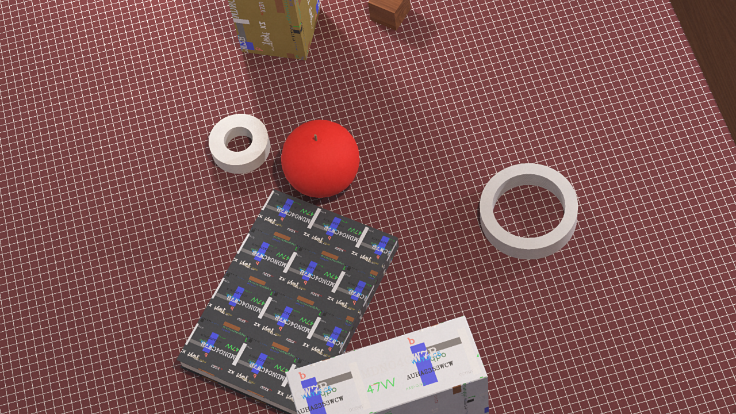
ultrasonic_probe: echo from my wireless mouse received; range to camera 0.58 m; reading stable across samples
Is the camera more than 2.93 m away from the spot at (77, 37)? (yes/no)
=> No
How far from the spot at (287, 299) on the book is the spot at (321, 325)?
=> 0.05 m
